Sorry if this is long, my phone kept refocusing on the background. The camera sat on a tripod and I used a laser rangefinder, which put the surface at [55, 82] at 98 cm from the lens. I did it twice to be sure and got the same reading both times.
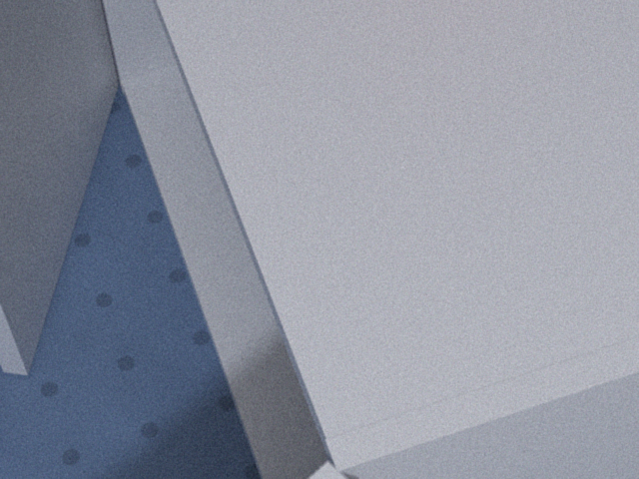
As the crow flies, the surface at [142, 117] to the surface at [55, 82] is 13 cm.
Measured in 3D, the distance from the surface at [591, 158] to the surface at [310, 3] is 15 cm.
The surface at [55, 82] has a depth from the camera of 98 cm.
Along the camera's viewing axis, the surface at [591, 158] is 67 cm out.
